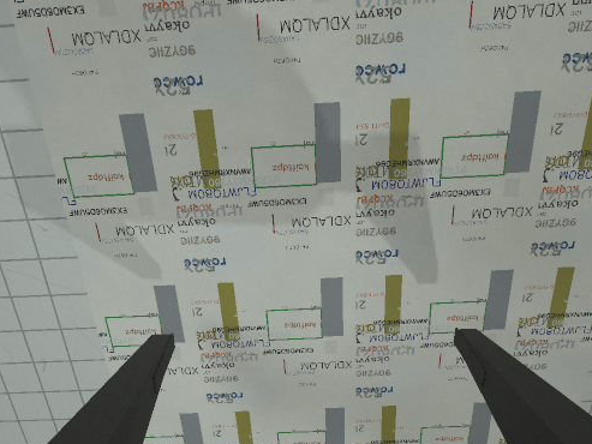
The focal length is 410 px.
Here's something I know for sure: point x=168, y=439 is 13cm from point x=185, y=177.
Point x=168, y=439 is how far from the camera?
Depth: 19.4cm.
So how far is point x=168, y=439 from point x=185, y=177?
It's 13cm.
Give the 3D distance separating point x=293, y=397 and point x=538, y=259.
It comes to 11.8cm.
